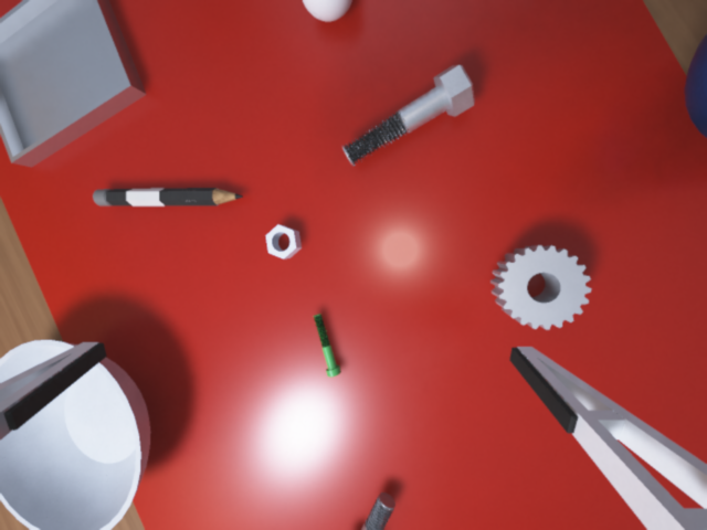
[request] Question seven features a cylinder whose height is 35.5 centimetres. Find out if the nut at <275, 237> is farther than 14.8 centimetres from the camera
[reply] yes
